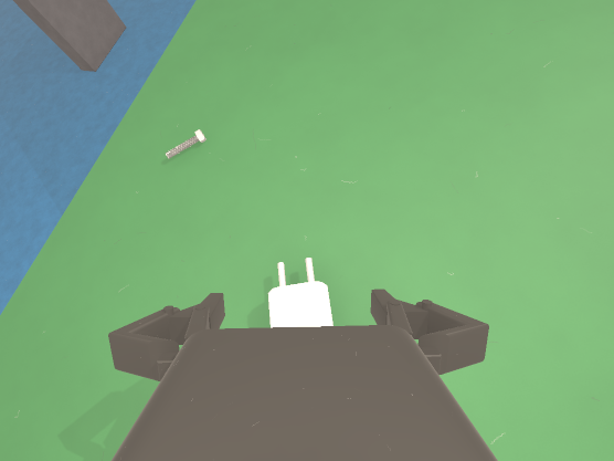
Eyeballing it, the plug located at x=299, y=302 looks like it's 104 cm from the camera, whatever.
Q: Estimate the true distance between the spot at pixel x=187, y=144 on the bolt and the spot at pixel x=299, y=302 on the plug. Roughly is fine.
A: 18 cm
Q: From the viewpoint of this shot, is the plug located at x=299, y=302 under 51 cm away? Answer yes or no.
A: Yes
